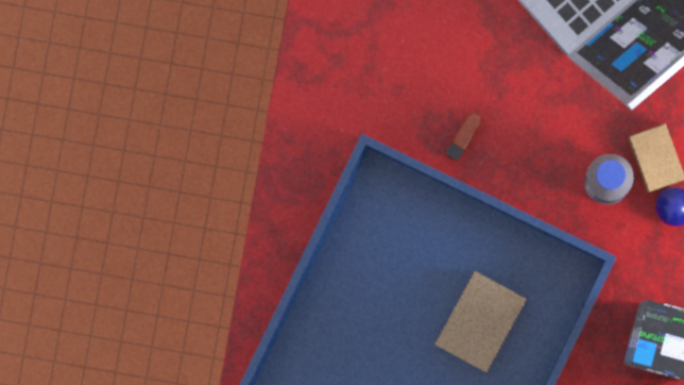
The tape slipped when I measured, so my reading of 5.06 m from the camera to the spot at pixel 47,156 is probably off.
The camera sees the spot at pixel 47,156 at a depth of 3.76 m.
